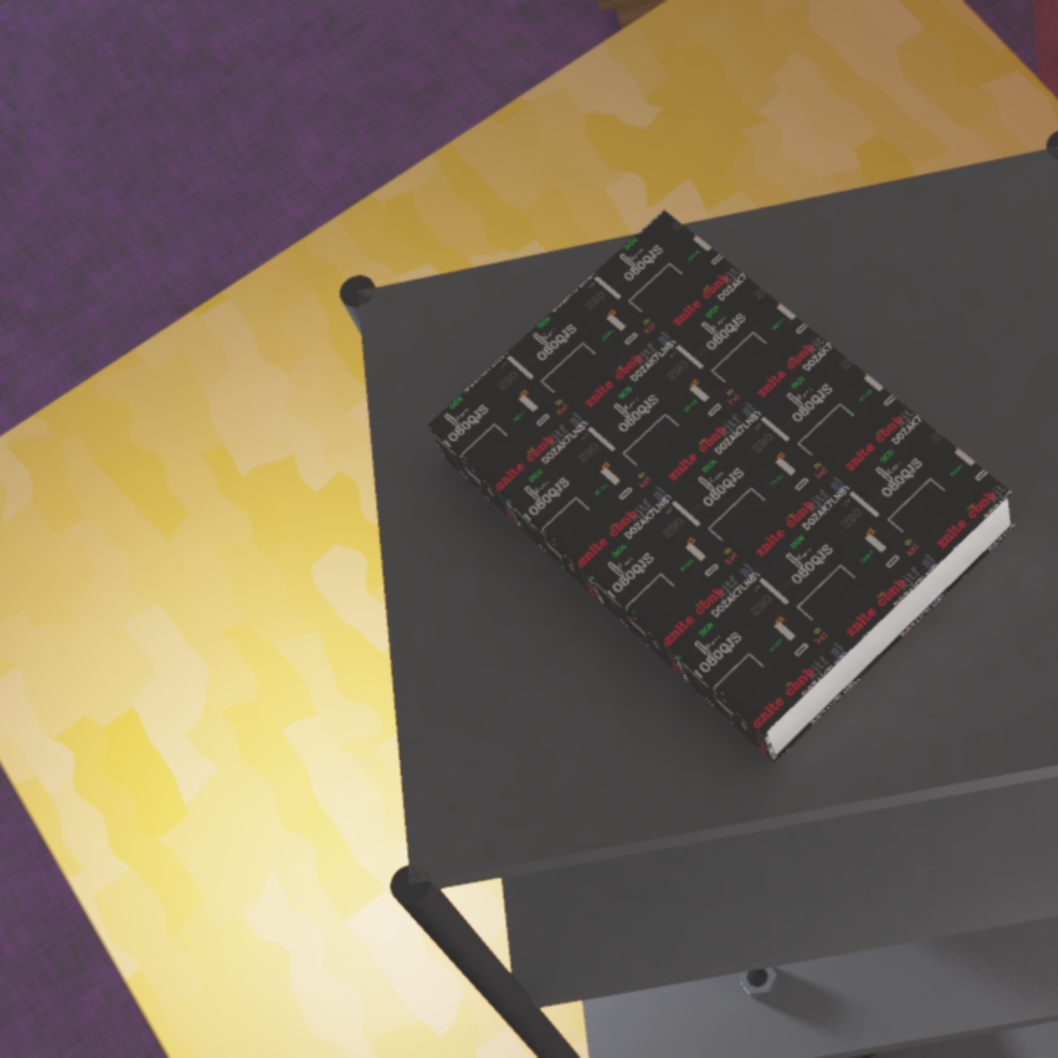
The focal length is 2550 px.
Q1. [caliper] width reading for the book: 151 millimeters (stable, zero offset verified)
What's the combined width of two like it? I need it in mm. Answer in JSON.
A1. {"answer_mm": 302}

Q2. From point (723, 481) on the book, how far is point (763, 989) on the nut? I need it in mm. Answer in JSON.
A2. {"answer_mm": 434}

